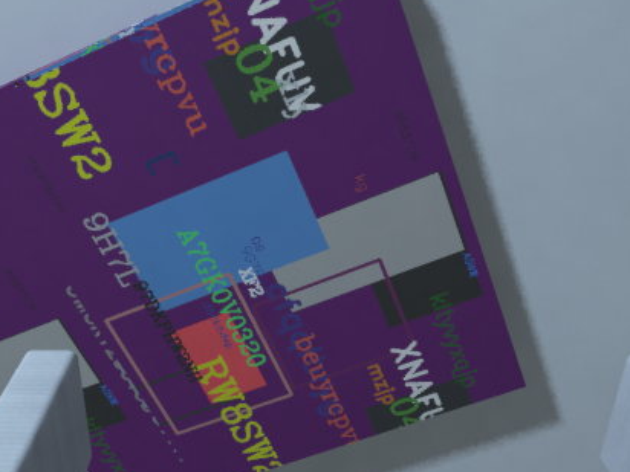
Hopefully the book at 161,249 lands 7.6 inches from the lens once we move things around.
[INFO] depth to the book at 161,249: 6.3 inches
